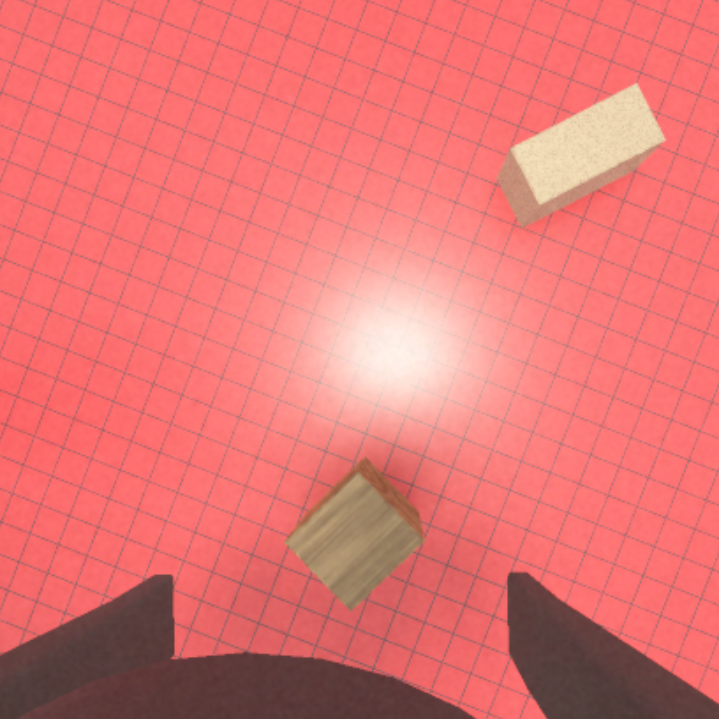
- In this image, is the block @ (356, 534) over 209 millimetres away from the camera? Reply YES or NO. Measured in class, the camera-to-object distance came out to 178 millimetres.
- NO.
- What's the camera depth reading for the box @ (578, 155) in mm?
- Around 200 millimetres.
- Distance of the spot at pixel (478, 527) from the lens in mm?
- Around 222 millimetres.
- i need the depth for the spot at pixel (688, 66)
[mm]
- Around 229 millimetres.
